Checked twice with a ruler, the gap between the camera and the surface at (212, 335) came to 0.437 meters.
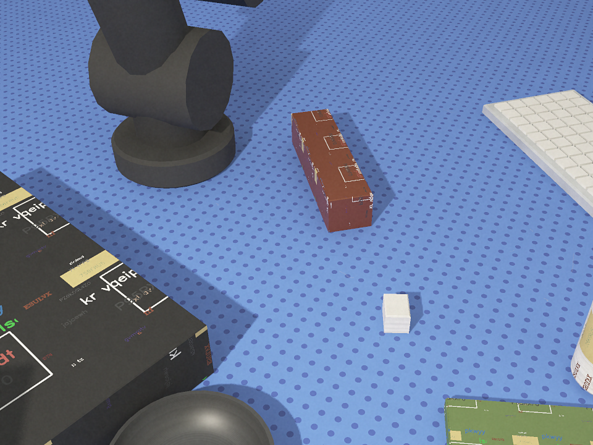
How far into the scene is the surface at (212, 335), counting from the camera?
0.437 meters
